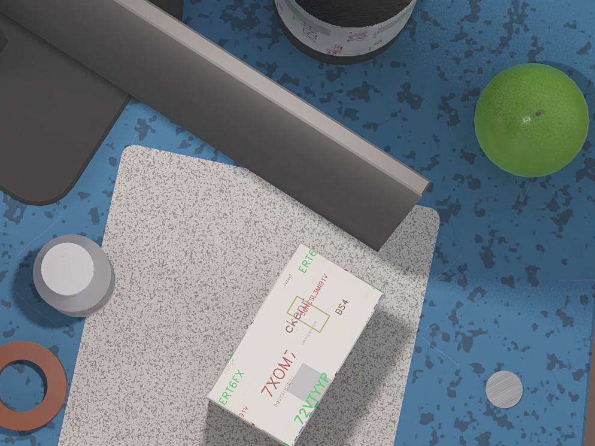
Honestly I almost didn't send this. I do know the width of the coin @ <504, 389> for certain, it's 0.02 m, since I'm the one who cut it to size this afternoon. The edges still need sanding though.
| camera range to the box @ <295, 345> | 1.3 m. |
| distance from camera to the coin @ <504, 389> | 1.44 m. |
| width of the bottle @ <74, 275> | 0.04 m. |
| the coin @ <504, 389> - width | 0.02 m. |
